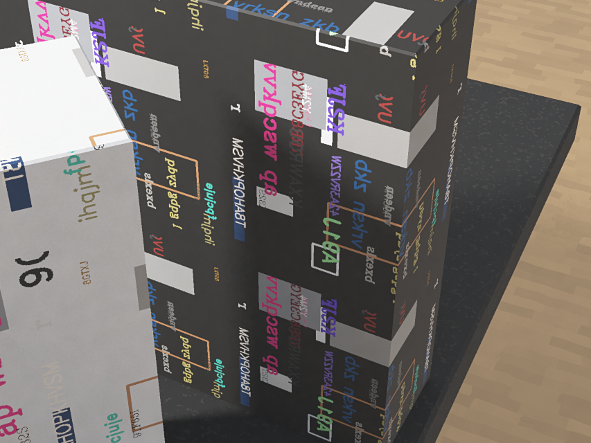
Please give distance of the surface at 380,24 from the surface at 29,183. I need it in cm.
Approx. 12.4cm
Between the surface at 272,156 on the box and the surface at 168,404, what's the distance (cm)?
Approx. 15.3cm
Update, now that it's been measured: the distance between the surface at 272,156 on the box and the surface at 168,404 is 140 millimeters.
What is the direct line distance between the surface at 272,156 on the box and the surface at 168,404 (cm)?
14cm
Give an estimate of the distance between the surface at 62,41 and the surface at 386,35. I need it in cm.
Approx. 9.6cm
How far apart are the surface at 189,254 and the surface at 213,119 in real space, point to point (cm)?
Approx. 6.6cm
